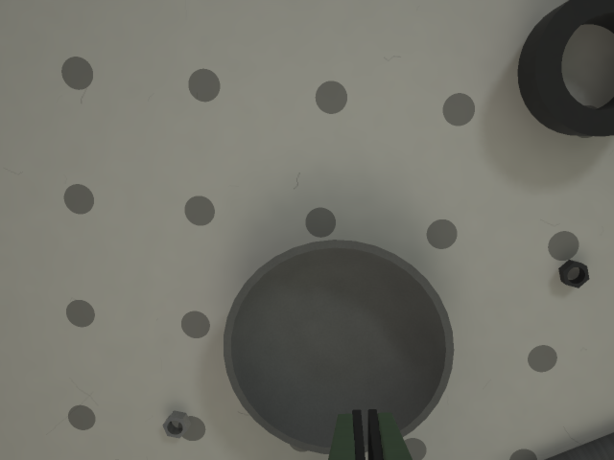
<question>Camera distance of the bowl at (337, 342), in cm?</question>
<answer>Its depth is about 20.8cm.</answer>
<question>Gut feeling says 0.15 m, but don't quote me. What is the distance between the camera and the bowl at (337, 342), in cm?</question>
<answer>Depth: 20.8cm.</answer>
